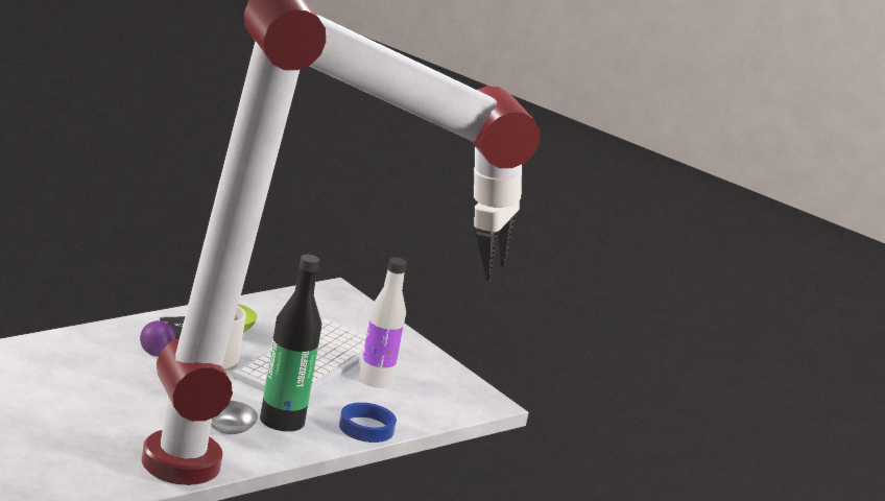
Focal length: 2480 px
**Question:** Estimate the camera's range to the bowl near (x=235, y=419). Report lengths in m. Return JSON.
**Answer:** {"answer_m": 4.1}

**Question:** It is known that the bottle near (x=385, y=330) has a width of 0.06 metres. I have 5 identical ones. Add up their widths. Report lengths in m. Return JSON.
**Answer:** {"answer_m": 0.3}

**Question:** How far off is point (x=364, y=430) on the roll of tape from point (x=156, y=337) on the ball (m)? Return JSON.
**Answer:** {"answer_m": 0.41}

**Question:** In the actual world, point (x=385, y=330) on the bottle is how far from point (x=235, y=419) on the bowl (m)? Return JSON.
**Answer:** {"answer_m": 0.33}

